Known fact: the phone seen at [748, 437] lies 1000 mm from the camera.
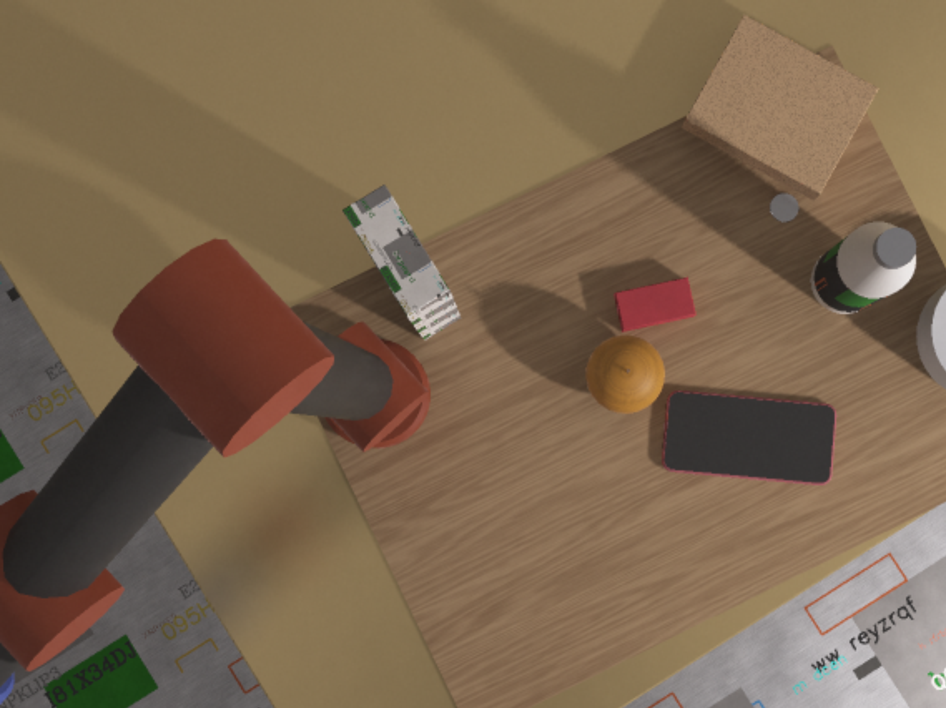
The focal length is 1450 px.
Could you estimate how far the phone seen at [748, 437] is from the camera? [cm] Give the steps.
Distance = 100.0 cm (your figure)
So the depth is 100.0 cm.
